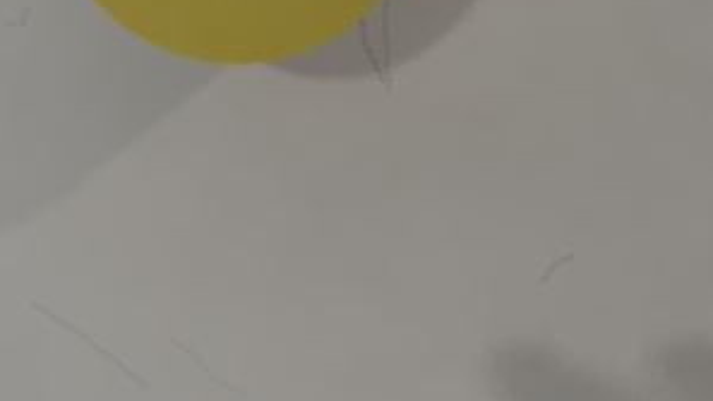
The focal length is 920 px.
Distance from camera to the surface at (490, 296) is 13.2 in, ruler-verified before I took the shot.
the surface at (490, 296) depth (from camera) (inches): 13.2
